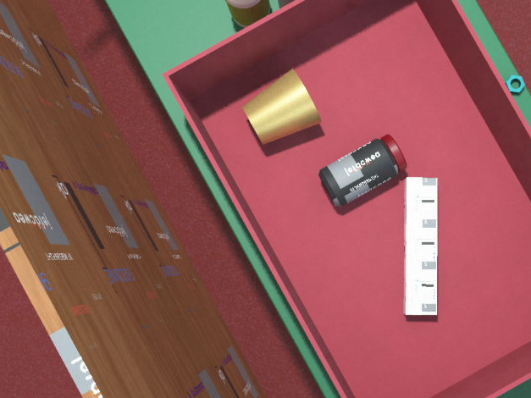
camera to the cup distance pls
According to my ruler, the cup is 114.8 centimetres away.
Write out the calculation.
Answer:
Depth = 114.8 cm (as stated)
No estimate is needed, so the answer is 114.8 cm.
